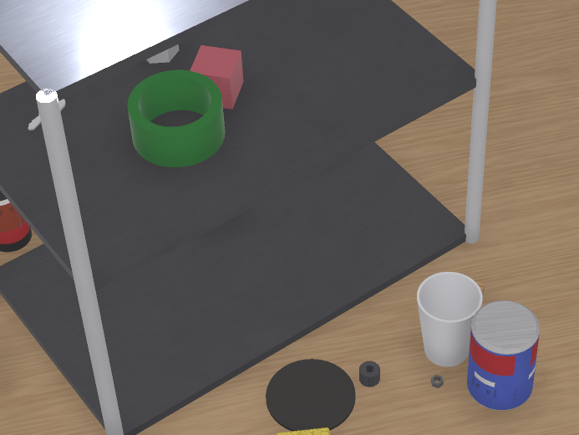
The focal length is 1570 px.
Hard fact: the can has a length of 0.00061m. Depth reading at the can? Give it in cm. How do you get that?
0.00061m can't be right, so I'll go by the picture.
Real size ≈ 12.6 cm
Endpoints: (497, 409), (508, 300)
Size in pixels = √((508 − 497)² + (409 − 300)²) = 110 px
Distance = focal length × real size / size in pixels = 1570 × 12.6 / 110 = 179.8 cm
